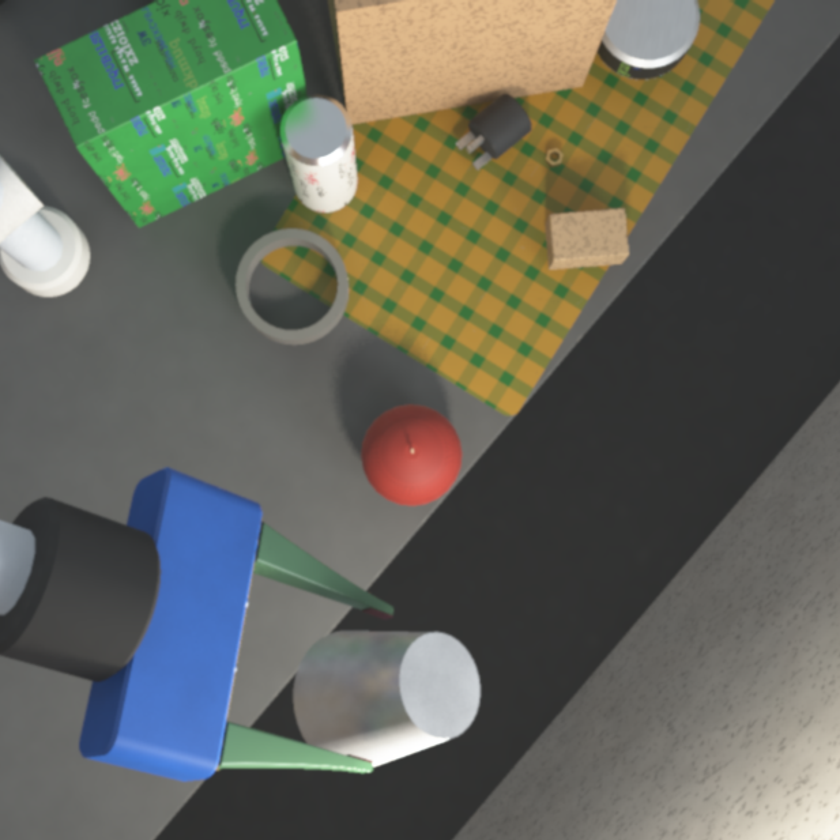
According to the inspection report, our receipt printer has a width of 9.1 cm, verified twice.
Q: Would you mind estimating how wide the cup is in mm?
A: 71
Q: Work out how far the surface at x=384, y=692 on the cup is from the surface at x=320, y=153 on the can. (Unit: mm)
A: 452
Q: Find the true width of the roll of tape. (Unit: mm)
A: 92
